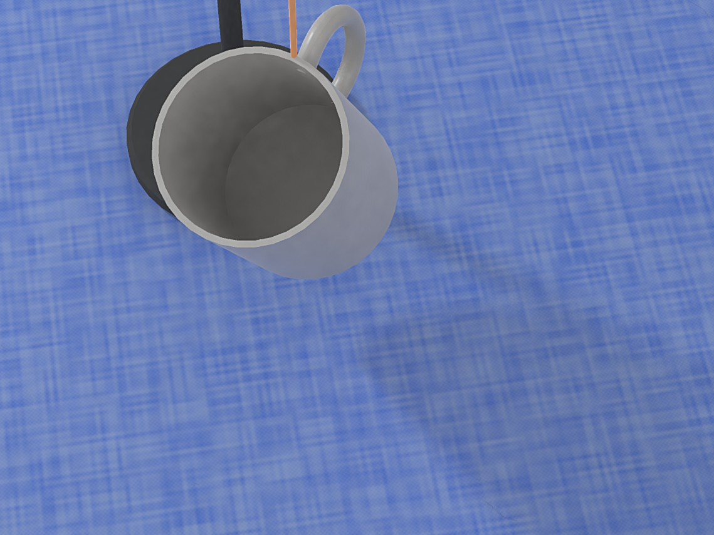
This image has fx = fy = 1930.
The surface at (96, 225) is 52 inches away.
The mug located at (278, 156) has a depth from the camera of 48.8 inches.
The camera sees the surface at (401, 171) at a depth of 53 inches.
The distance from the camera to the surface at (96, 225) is 52 inches.
